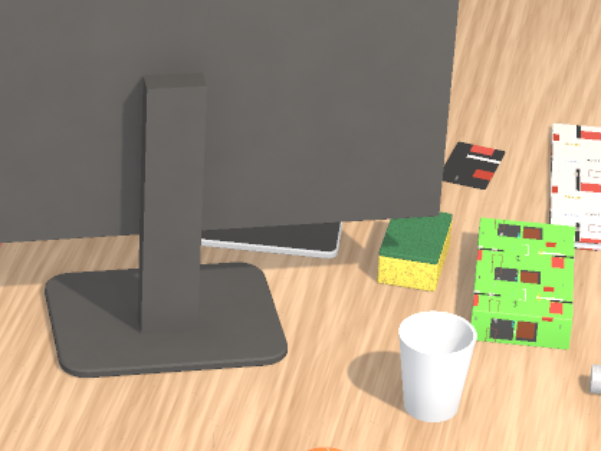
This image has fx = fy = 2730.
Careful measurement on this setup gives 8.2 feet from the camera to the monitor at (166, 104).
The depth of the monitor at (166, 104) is 8.2 feet.
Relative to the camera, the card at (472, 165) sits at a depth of 9.7 feet.
